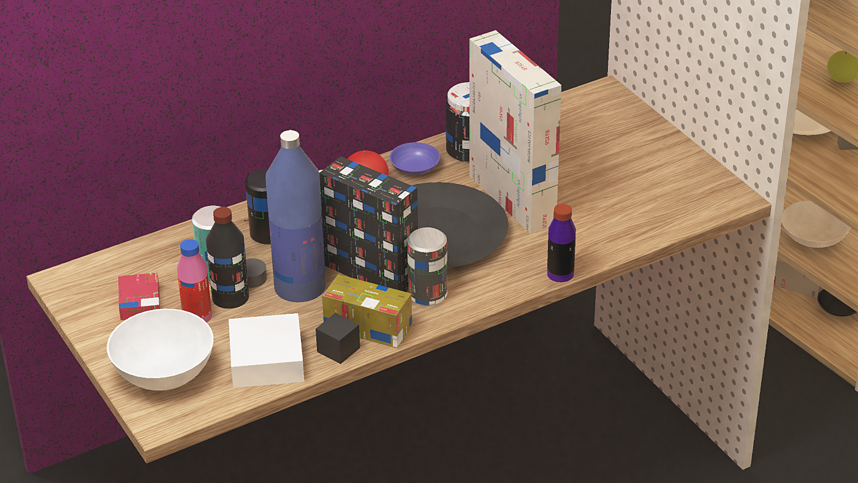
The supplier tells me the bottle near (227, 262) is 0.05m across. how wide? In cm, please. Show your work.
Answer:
Physical span ~ 5.0 cm, as given
No estimate is needed, so the answer is 5.0 cm.
